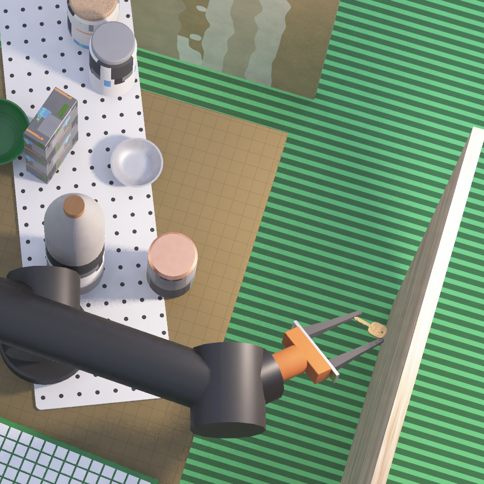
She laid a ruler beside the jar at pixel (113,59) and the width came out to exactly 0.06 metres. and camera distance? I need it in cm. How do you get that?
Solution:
Physical size ≈ 6.0 cm (from the question)
Opposite edges: (89, 59), (136, 59)
Size in pixels = 136 - 89 = 47 px
Focal length ≈ 2350 px
Distance = focal length * physical size / size in pixels = 2350 * 6.0 / 47 = 300.0 cm
